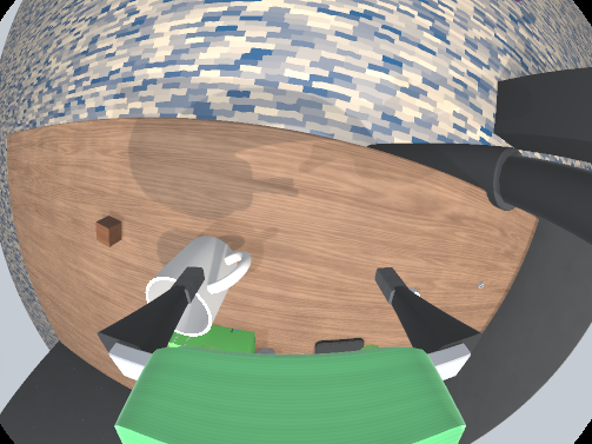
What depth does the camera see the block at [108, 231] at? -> ~9 inches
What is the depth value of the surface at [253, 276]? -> ~10 inches
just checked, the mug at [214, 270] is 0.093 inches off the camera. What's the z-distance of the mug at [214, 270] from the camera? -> That 0.093 inches doesn't fit this picture. I'd estimate 8 inches.
